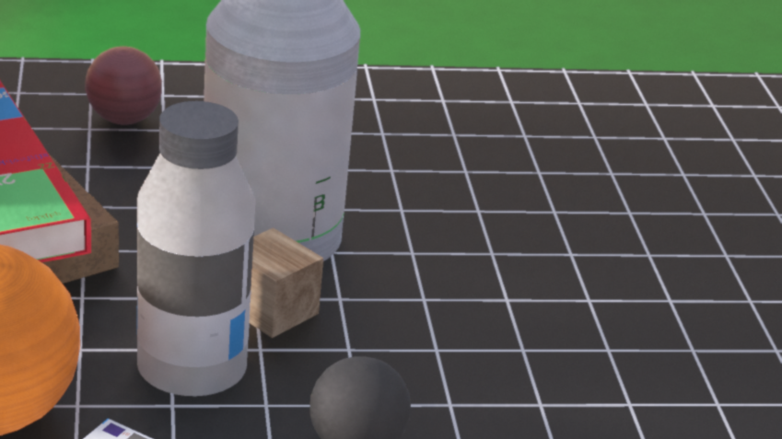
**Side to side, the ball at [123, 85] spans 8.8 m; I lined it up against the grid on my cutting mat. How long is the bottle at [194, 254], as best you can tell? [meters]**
It's about 0.121 m long.

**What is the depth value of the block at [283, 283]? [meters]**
Somewhere near 0.694 m.

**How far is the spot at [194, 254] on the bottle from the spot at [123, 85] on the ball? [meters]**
0.222 m

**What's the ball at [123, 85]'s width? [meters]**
About 0.038 m, going by the photo. Is 8.8 m a typo?

